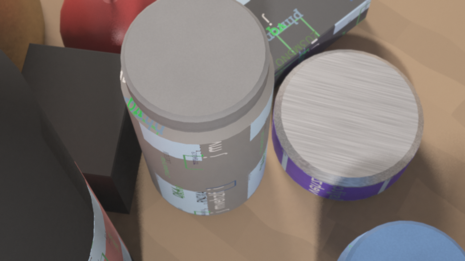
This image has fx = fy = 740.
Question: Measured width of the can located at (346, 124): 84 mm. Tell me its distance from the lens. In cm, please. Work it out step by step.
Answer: Real size = 8.4 cm (as stated)
Edges: (278, 91), (412, 158)
Size in the image = √((412 − 278)² + (158 − 91)²) = 150 px
Depth = focal length × real size ÷ size in the image = 740 × 8.4 ÷ 150 = 41.4 cm
